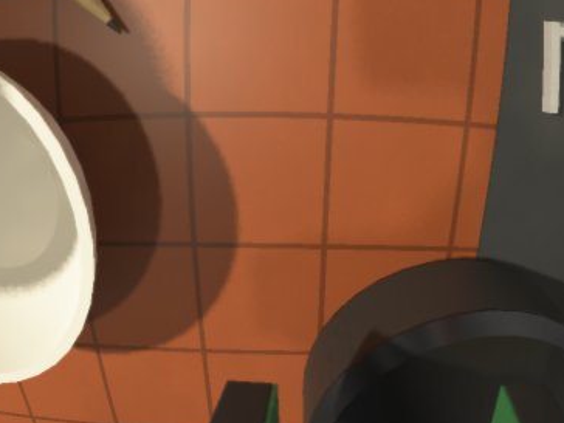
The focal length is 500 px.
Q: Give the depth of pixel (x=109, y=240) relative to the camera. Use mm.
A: 134 mm
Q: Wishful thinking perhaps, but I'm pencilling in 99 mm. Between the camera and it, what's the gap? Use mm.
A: 134 mm
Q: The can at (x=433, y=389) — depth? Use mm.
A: 106 mm
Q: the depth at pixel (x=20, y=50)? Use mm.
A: 116 mm
